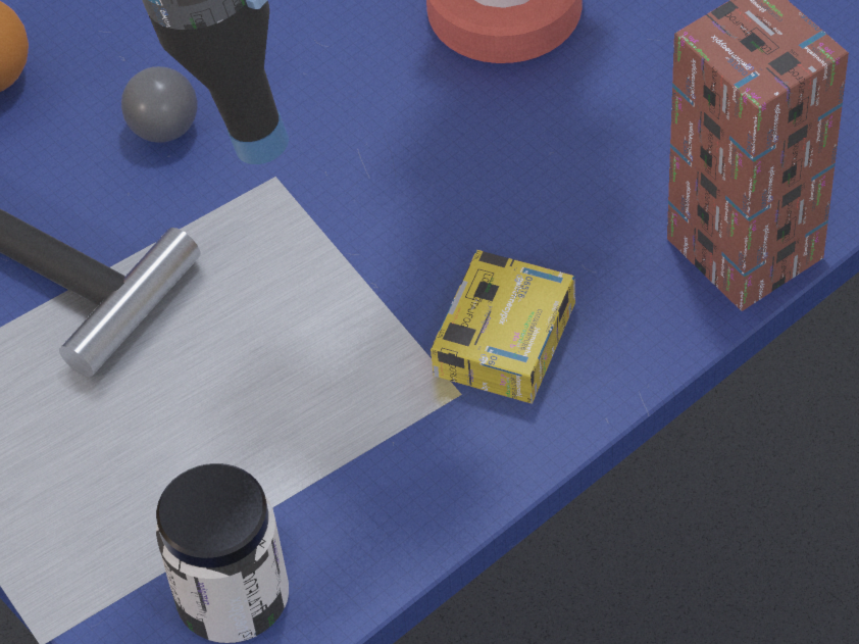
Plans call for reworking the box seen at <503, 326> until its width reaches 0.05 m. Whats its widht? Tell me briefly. Something like 0.07 m.
